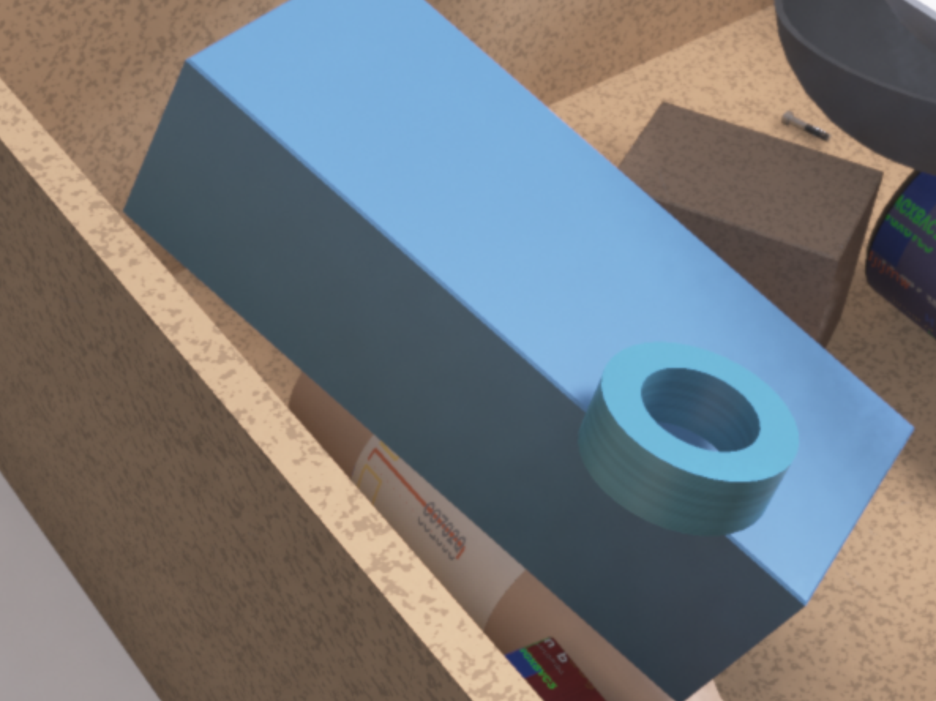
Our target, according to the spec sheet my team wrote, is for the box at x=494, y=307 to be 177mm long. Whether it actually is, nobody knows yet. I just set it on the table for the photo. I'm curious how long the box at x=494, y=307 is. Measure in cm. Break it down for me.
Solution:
Depth ≈ 42.6 cm
Endpoints: (209, 45), (817, 585)
Span in pixels = √((817 − 209)² + (585 − 45)²) = 813 px
Focal length ≈ 1580 px
Physical span = depth × span in pixels / focal length = 42.6 × 813 / 1580 = 21.9 cm
